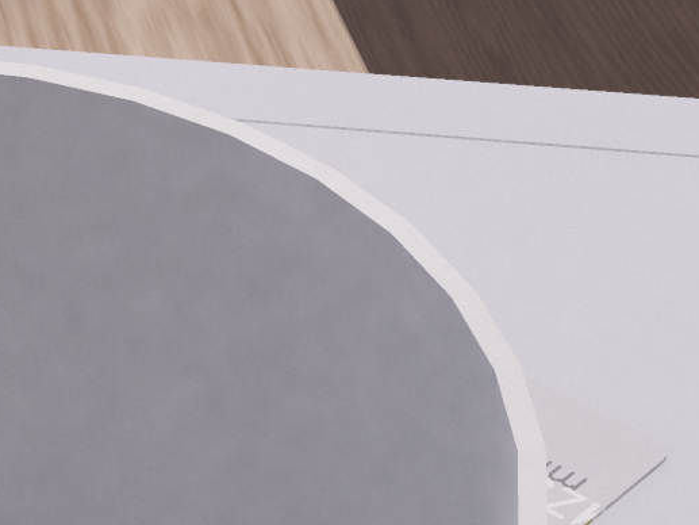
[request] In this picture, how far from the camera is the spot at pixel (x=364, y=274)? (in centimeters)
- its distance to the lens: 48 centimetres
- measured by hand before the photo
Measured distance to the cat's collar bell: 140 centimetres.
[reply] The spot at pixel (x=364, y=274) is at a depth of 48 centimetres.
